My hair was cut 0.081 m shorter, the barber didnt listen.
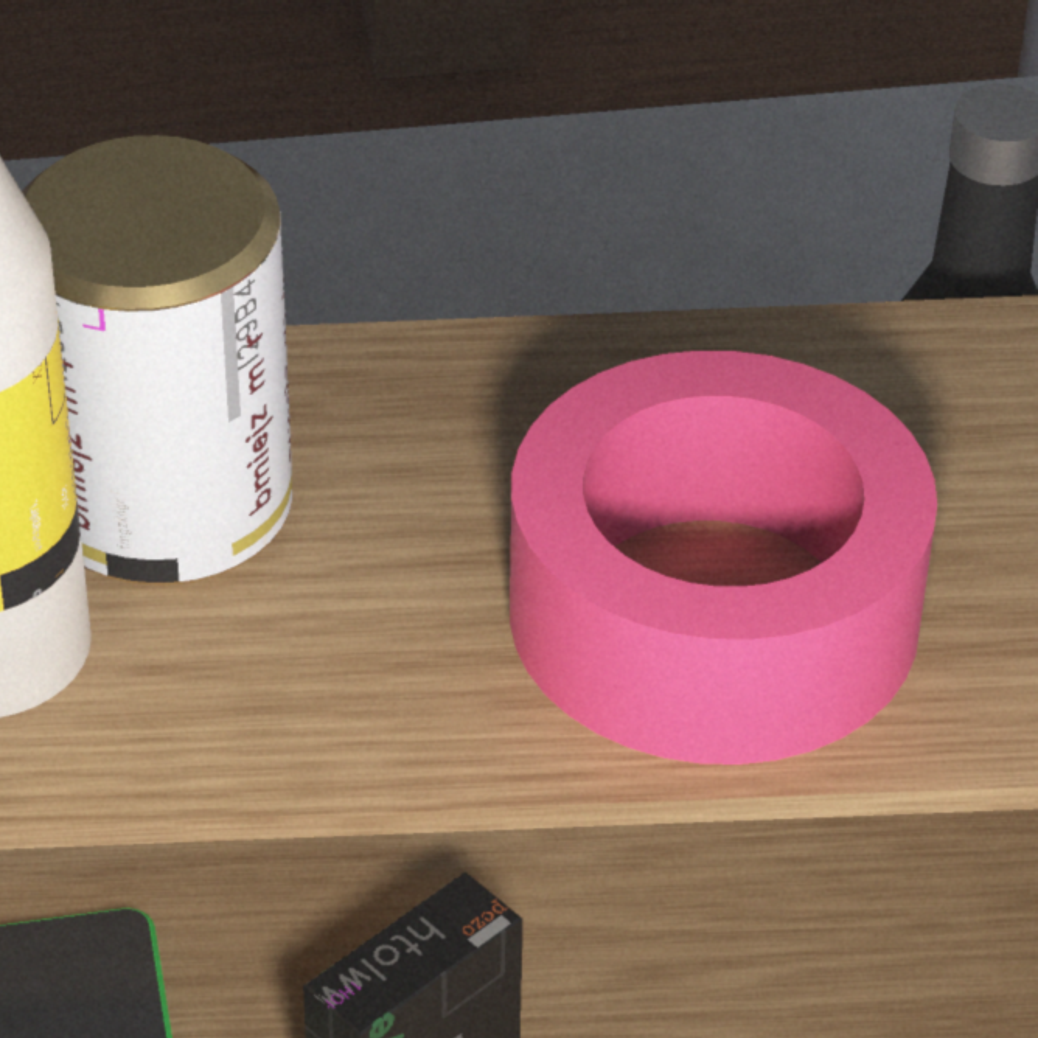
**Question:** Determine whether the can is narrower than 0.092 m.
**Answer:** yes

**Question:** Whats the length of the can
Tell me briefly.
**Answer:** Maybe 0.125 m.

